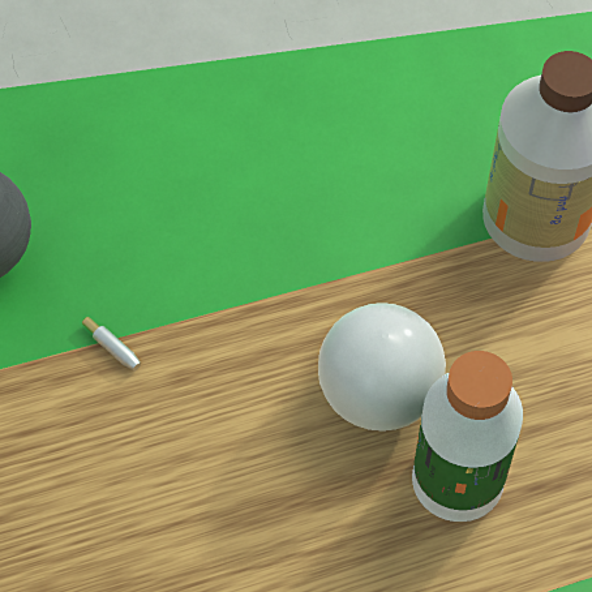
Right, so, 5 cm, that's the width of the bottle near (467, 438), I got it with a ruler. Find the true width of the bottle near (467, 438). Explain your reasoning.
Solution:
Real size ~ 5.0 cm (as stated)
Answer: 5.0 cm
